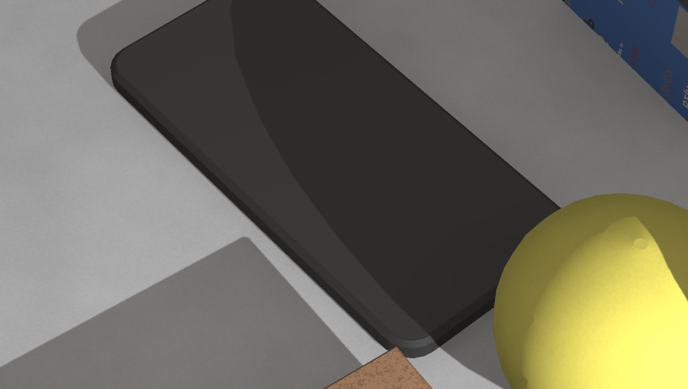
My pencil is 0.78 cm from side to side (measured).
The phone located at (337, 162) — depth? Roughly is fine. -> around 53 cm
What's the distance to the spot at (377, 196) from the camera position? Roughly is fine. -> around 52 cm
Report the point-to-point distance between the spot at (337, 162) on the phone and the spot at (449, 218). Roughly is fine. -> around 4 cm
